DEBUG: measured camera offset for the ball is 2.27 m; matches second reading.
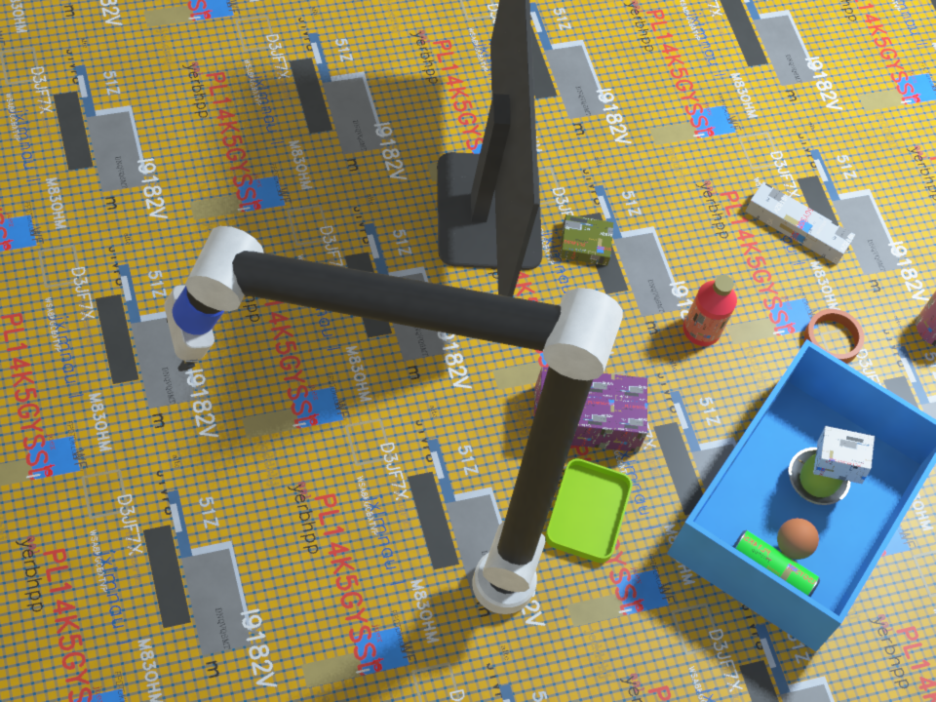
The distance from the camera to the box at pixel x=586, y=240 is 2.51 m.
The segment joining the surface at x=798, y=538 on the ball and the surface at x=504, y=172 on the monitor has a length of 0.62 m.
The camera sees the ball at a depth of 2.27 m.
